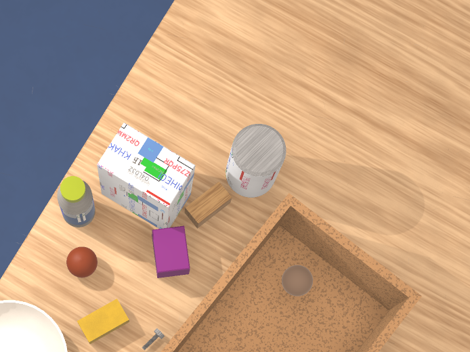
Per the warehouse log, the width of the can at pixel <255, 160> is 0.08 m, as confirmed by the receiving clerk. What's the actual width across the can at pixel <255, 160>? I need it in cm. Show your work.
Physical size ~ 8.0 cm (from the question)
Answer: 8.0 cm
